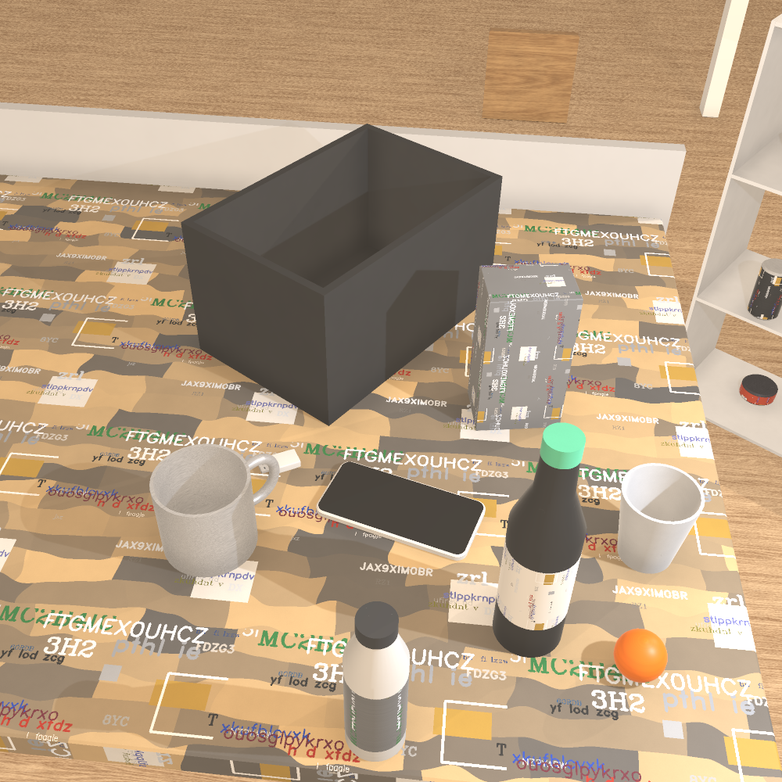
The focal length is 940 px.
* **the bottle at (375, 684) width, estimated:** 46 millimeters
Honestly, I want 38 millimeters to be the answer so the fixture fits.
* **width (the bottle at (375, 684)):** 46 millimeters
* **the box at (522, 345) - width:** 103 millimeters
